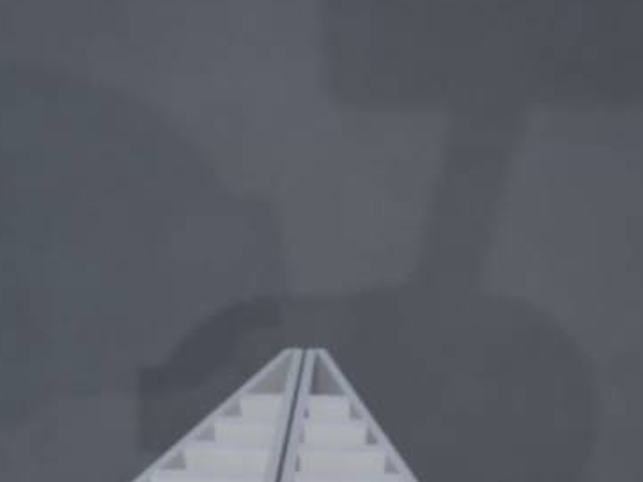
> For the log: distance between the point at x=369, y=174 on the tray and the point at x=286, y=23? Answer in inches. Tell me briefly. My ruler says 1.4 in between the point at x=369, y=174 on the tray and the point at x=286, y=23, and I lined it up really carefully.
It comes to 1.4 in.
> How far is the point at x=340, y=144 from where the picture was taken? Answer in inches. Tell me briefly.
It's 6 in away.
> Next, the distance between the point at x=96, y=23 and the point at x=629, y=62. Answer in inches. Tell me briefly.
4.4 in
